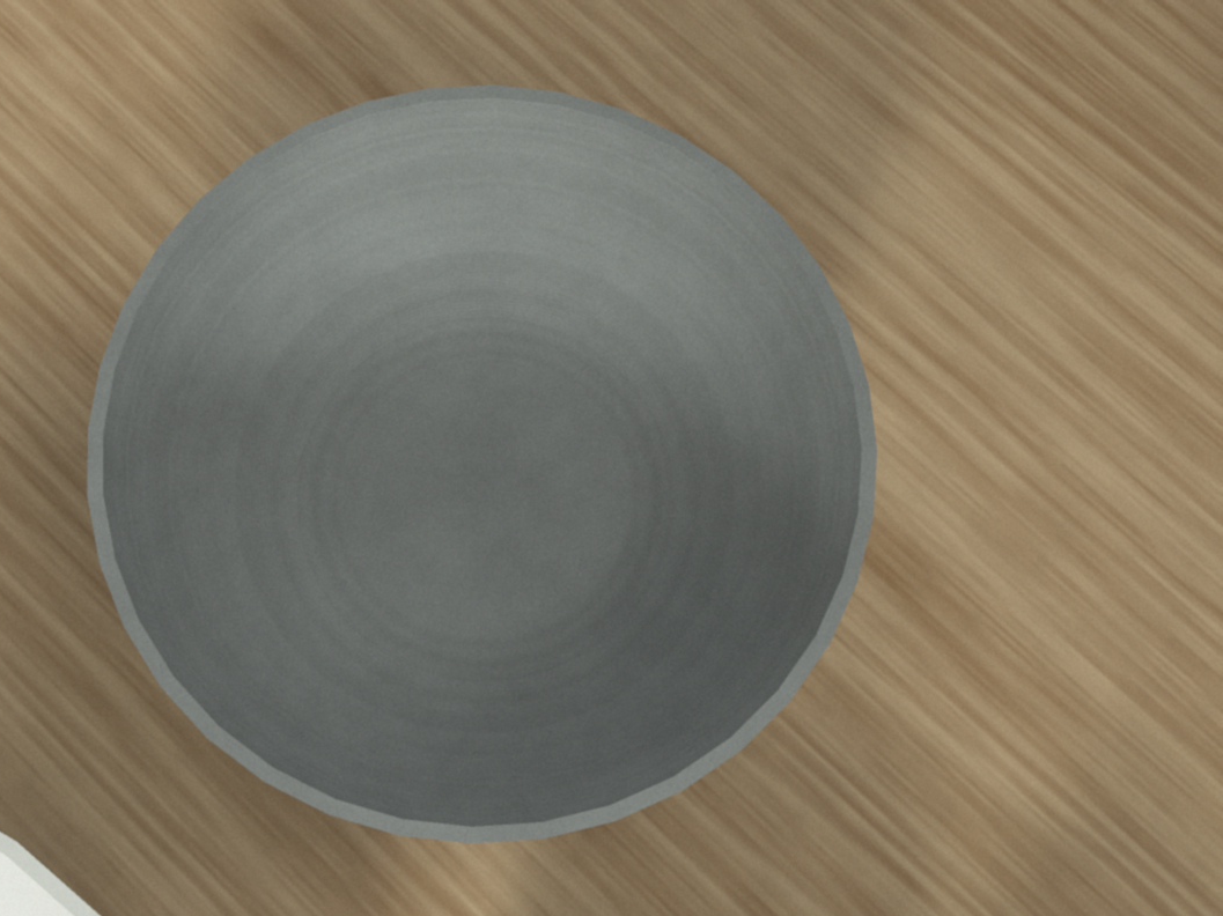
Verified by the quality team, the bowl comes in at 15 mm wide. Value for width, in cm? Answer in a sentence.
15 mm can't be right. It looks like about 15.3cm.
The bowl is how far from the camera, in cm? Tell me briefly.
33.7cm or so.
